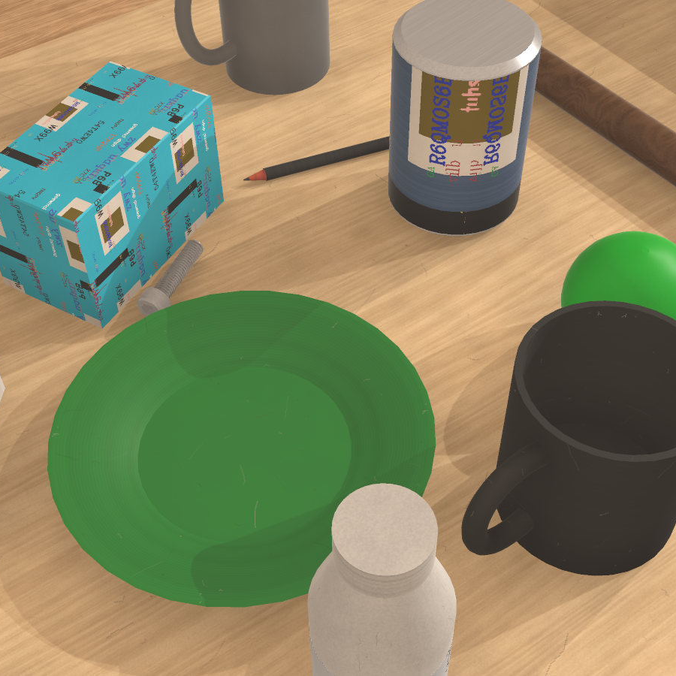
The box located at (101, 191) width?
3.9 inches
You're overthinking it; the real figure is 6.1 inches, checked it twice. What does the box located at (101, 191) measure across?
6.1 inches
